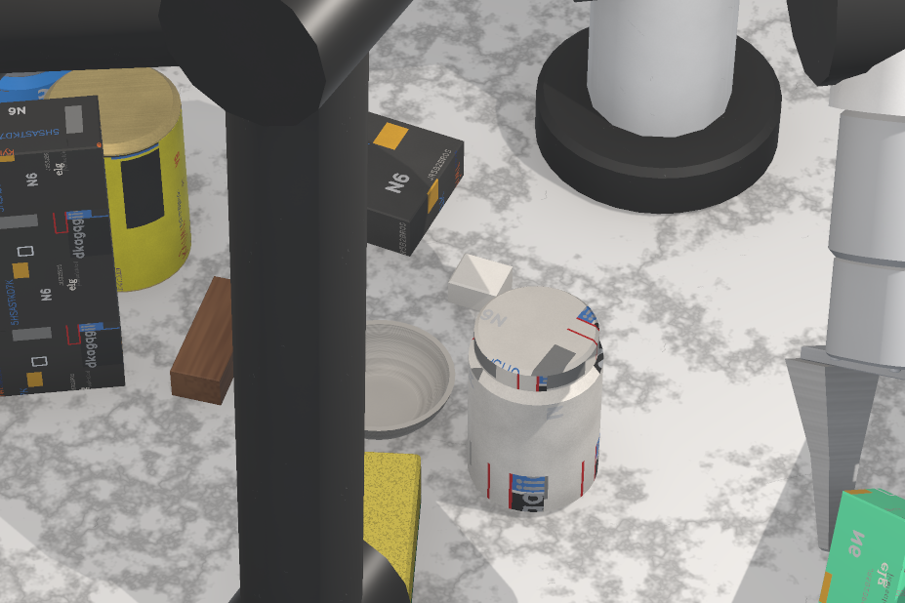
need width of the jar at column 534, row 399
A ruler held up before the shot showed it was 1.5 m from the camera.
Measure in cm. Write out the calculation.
Depth ≈ 150.0 cm (your figure)
Opposite edges: (468, 396), (600, 401)
Apparent size = √((600 - 468)² + (401 - 396)²) = 132 px
Focal length ≈ 3340 px
Real size = depth · apparent size / focal length = 150.0 · 132 / 3340 = 5.9 cm
